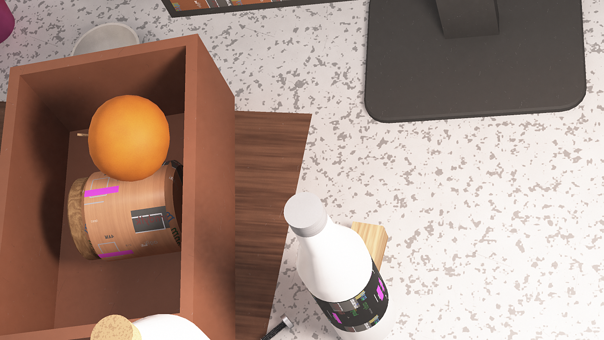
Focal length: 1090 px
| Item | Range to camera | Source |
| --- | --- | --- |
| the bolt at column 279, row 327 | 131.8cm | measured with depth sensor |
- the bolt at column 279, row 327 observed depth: 131.8cm.
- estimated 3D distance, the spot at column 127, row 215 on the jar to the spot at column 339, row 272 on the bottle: 32.8cm.
